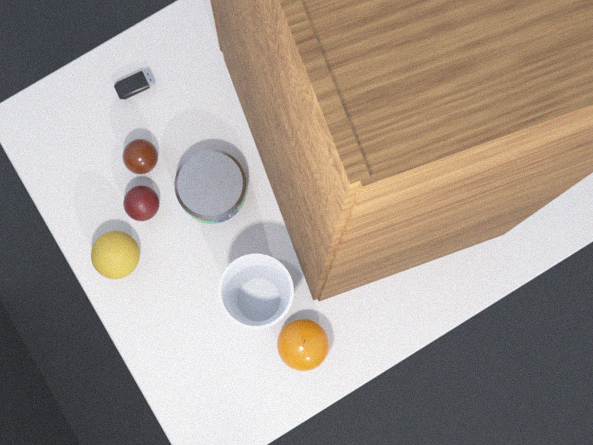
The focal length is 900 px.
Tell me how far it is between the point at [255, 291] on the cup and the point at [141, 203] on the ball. Approx. 16.9 cm
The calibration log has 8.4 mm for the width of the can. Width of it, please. It looks closer to 8.4 cm, so I'd double-check that 8.4 mm.
